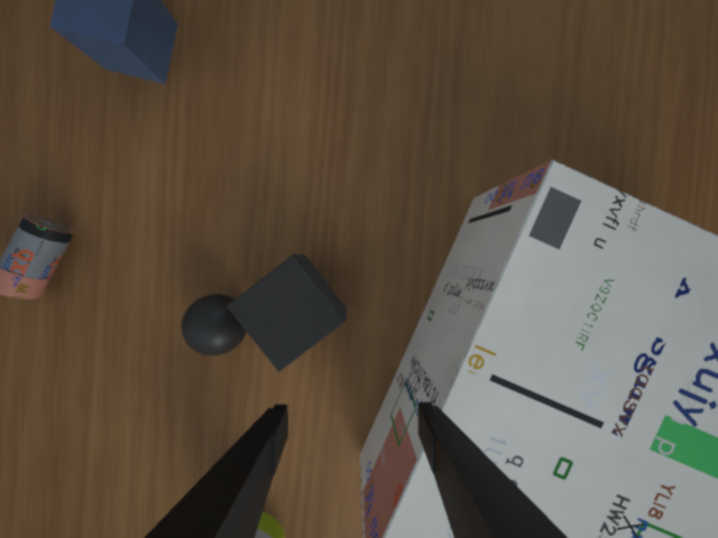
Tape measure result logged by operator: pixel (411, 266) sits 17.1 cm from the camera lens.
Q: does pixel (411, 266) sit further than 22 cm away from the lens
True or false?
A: False
